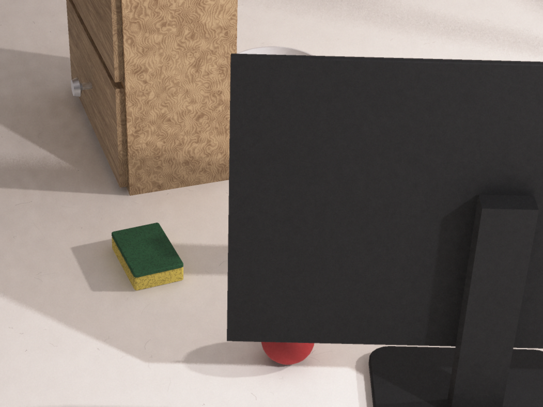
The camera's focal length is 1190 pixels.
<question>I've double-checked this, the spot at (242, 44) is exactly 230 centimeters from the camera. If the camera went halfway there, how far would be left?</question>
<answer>Going by the figure you gave, it's 115 centimeters.</answer>
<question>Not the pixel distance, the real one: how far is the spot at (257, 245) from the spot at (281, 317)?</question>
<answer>Straight-line distance, the spot at (257, 245) to the spot at (281, 317): 10.8 centimeters.</answer>
